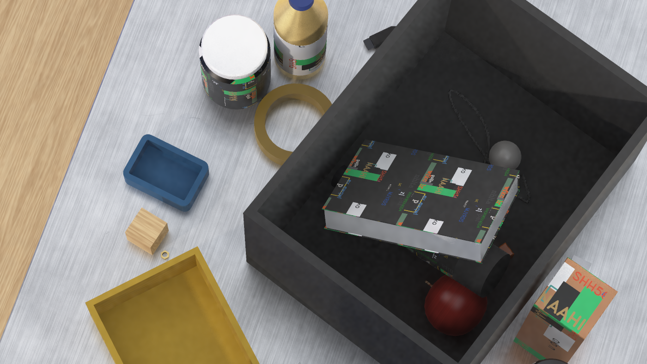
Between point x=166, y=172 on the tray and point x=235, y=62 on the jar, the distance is 0.18 m.
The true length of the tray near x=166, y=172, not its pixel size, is 0.1 m.
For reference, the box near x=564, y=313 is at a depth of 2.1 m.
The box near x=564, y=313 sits 2.1 m from the camera.
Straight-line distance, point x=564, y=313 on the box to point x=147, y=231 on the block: 0.51 m.
